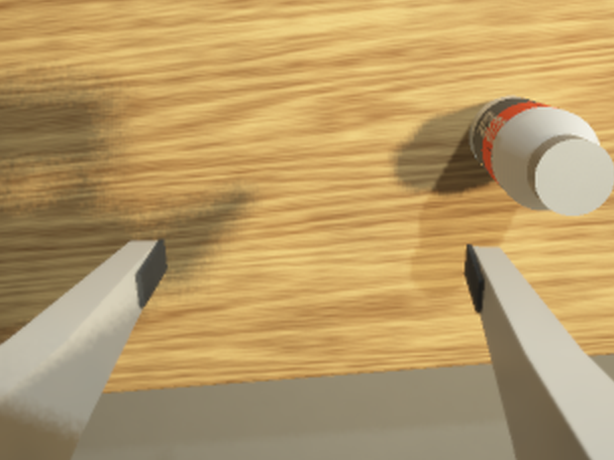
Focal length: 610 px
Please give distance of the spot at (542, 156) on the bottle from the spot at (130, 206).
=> 25cm
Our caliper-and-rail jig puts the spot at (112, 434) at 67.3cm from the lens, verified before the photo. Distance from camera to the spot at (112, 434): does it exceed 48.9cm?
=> Yes
